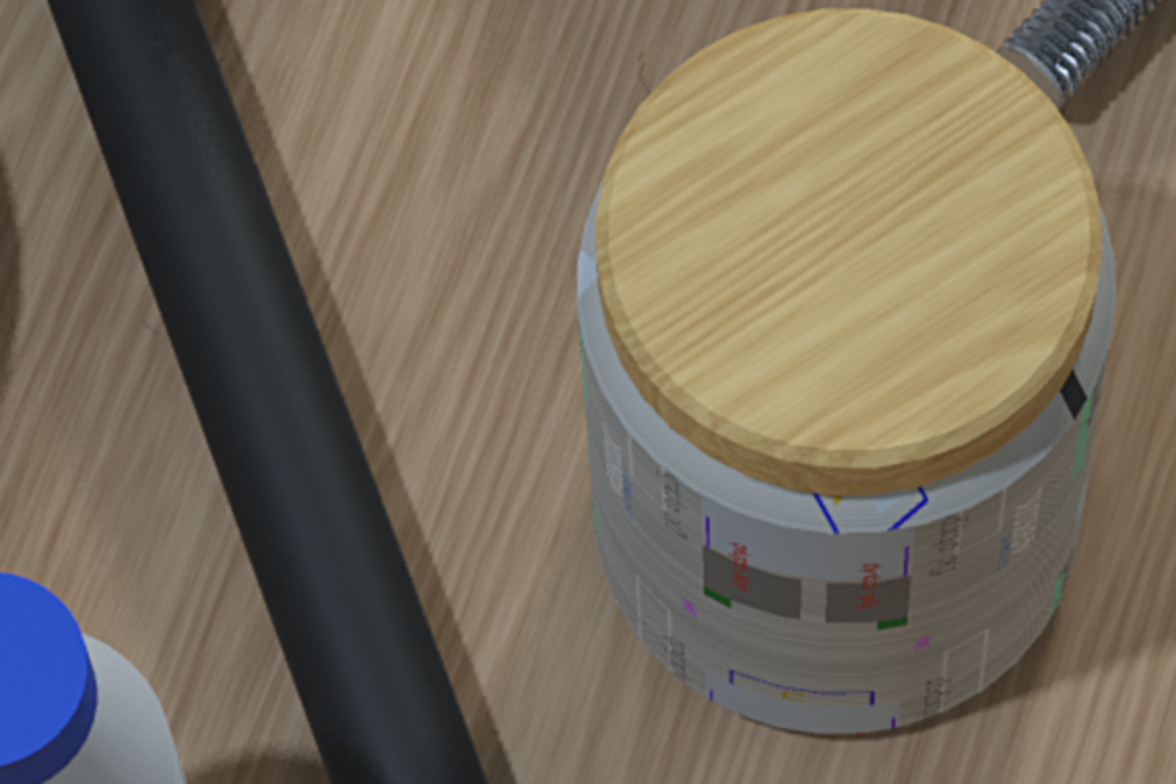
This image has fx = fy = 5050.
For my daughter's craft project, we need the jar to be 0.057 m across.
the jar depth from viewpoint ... 0.763 m
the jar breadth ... 0.081 m
